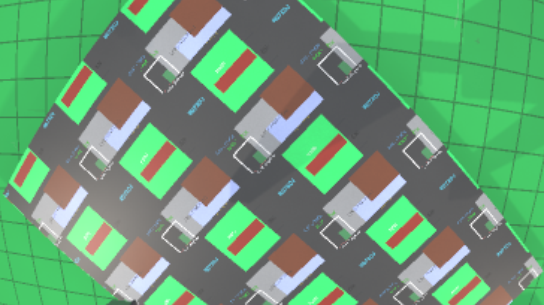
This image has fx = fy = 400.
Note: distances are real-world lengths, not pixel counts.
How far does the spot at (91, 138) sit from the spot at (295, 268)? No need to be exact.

11 centimetres

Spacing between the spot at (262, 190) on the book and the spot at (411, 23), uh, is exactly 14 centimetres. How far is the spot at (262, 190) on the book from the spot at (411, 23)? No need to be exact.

14 centimetres

